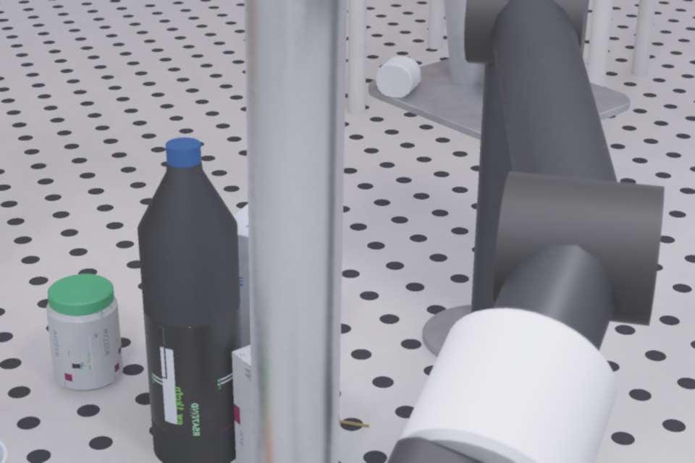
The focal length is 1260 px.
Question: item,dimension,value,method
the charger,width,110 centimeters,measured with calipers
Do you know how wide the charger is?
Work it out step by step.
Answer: 110 centimeters can't be right, so I'll go by the picture.
Distance from the camera: about 124.7 cm
Edges: (381, 92), (415, 61)
Apparent size = sqrt((415 - 381)^2 + (92 - 61)^2) = 46 px
Physical size = distance from the camera * apparent size / focal length = 124.7 * 46 / 1260 = 4.6 cm
